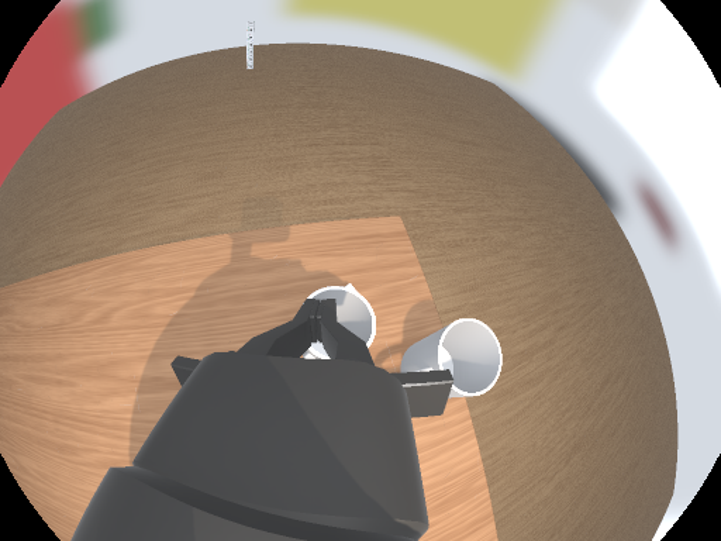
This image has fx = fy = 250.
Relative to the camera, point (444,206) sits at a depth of 1356 mm.
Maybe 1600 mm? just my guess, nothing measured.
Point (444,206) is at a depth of 1356 mm.
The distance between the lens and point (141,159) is 1109 mm.
